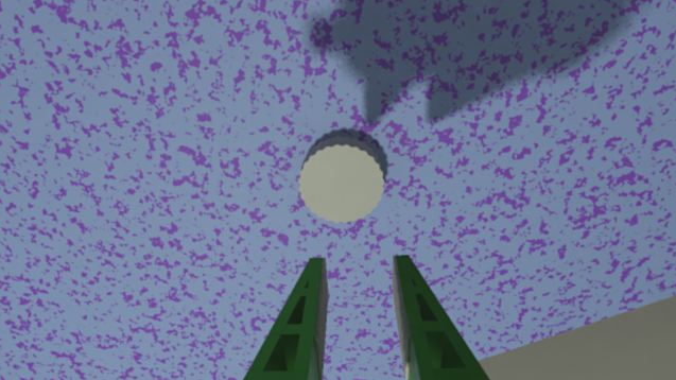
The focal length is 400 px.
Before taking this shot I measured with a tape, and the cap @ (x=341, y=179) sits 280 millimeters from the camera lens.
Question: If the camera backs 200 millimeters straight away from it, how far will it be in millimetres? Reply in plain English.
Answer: That comes to 480 millimeters.

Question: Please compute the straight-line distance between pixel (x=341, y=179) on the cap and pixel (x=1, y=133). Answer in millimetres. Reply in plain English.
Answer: 247 millimeters

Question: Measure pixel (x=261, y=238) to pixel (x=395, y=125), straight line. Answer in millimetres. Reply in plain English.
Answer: It comes to 138 millimeters.

